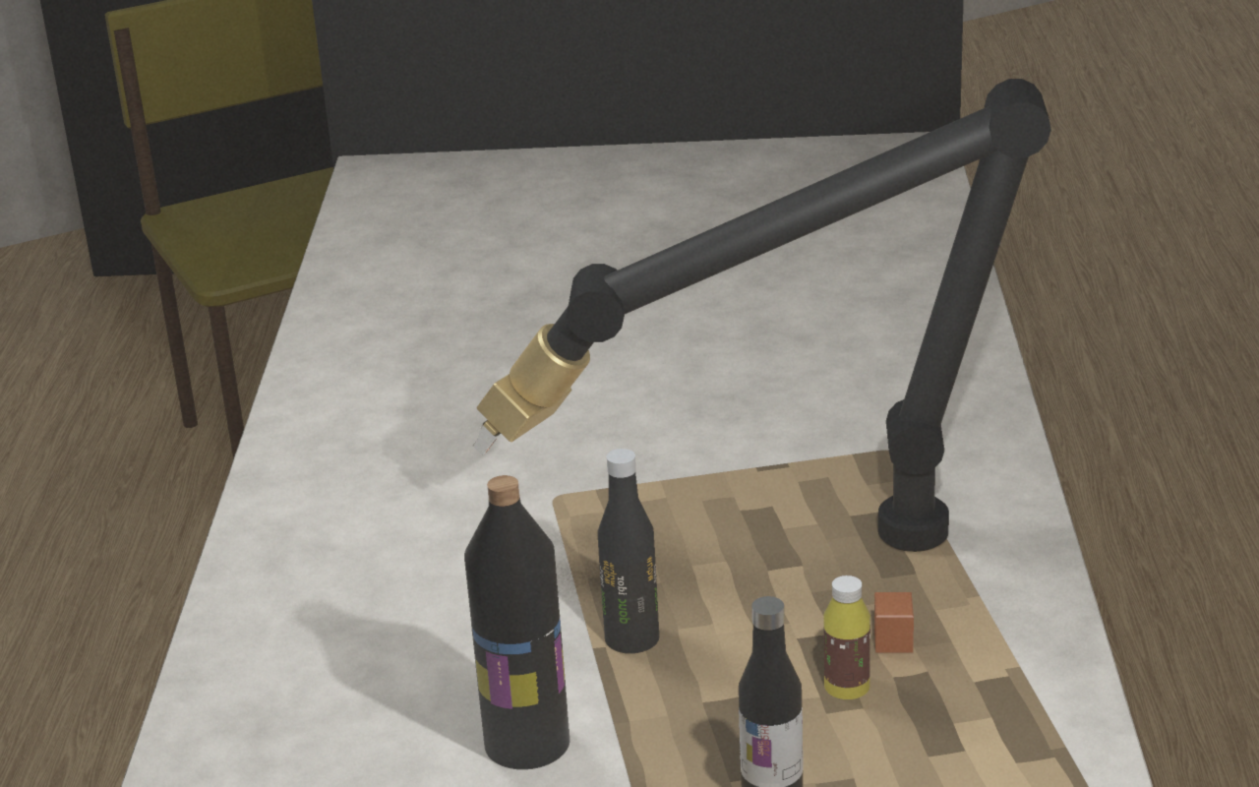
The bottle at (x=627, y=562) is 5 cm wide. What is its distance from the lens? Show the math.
Real span = 5.0 cm, as given
Opposite edges: (599, 552), (654, 549)
Apparent span = sqrt((654 - 599)^2 + (552 - 549)^2) = 55 px
Focal length ≈ 2130 px
Distance = focal length * real span / apparent span = 2130 * 5.0 / 55 = 193.6 cm
